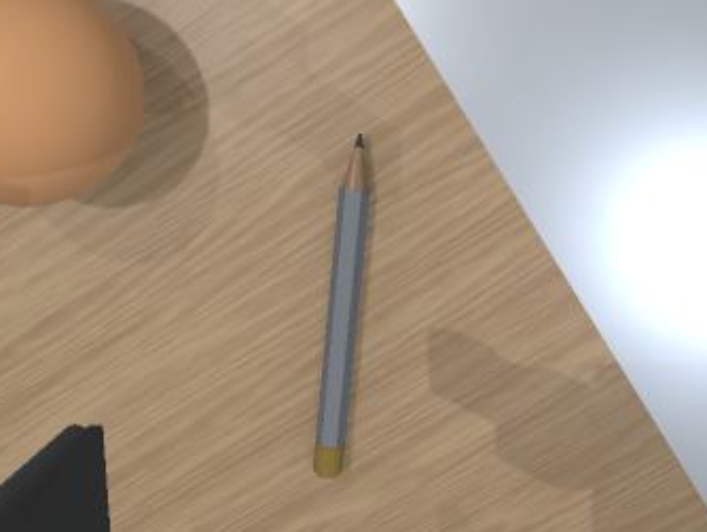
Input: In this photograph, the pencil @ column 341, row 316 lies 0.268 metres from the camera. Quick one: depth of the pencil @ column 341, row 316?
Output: 0.268 metres
